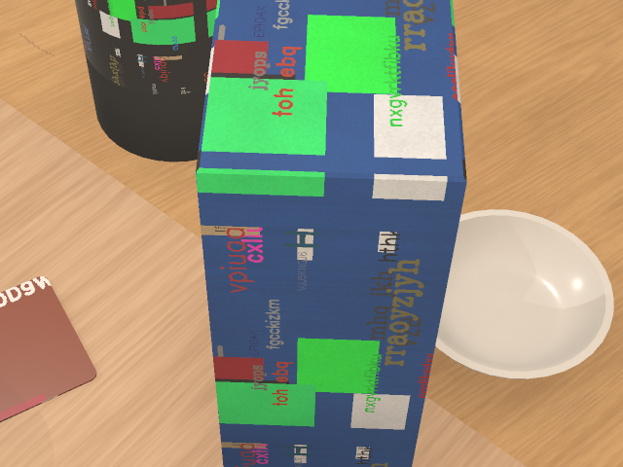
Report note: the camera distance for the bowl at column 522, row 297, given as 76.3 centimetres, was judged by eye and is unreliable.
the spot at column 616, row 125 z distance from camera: 49.6 centimetres
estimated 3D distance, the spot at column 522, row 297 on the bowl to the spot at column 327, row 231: 19.3 centimetres
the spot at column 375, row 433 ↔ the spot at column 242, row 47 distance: 12.8 centimetres
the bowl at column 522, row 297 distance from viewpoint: 43.1 centimetres
